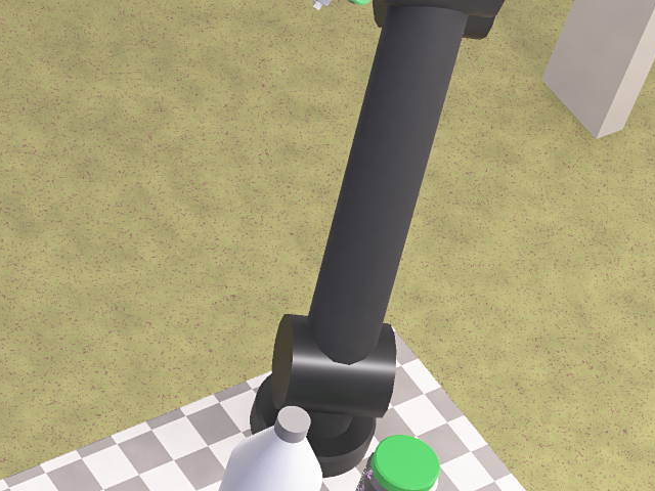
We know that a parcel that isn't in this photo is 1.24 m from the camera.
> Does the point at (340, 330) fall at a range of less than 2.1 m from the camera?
no
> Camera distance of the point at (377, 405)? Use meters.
2.54 m
